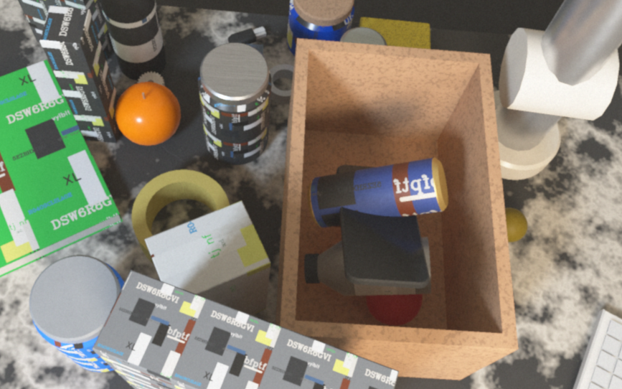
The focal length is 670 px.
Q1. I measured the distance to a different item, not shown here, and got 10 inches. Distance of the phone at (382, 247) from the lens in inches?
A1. 24.7 inches

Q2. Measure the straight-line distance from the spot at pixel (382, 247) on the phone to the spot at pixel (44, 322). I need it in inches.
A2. 12 inches

